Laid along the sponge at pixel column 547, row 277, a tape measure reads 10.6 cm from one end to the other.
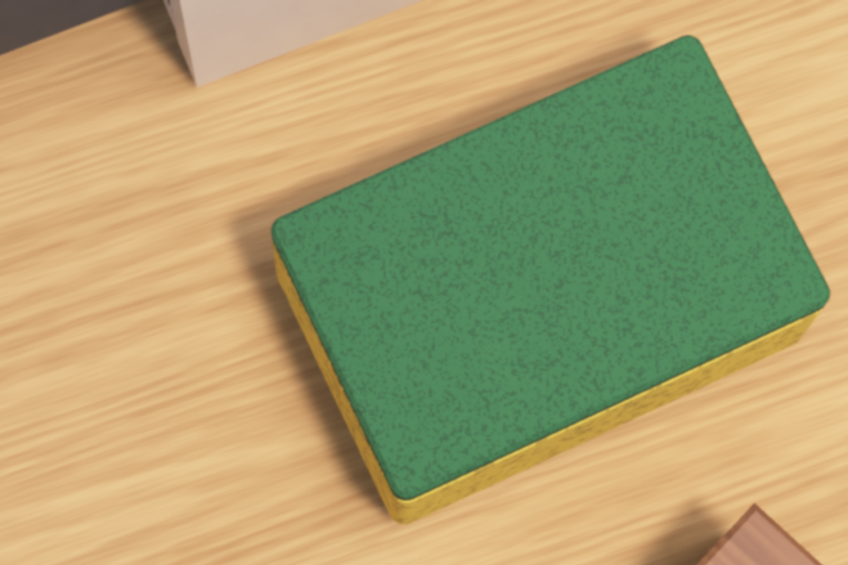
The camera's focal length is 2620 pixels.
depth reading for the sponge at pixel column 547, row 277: 56 cm
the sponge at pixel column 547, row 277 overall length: 10.6 cm
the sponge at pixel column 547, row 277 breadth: 7.3 cm
